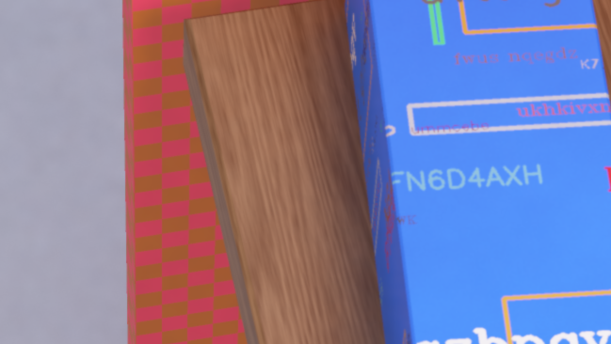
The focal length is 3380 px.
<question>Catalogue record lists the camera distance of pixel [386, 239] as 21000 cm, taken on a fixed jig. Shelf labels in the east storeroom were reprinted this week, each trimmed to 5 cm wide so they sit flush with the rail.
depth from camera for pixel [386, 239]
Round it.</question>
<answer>I think there's been a mix-up: it looks like 103 cm, not 21000 cm.</answer>
